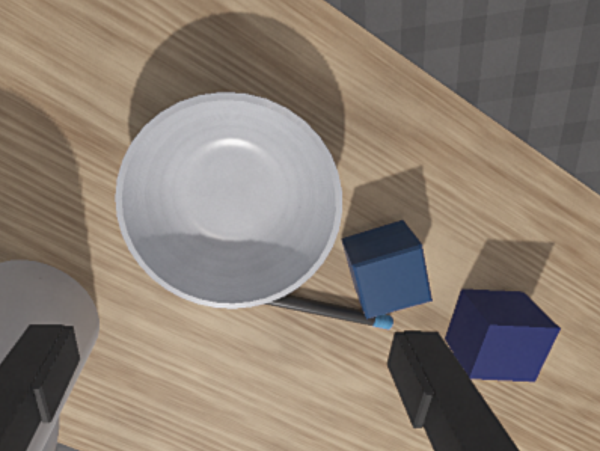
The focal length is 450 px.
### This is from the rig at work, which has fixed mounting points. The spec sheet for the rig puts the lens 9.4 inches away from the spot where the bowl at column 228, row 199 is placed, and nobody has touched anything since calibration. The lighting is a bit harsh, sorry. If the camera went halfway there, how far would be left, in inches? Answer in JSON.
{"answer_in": 4.7}

